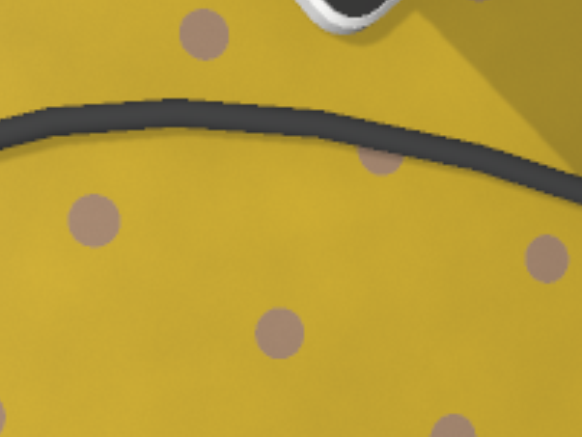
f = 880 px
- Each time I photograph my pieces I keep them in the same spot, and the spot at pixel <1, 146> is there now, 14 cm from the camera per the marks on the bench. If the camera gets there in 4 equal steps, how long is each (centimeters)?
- 3.5 cm.
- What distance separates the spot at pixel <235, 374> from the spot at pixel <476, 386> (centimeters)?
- Approximately 4.6 cm.
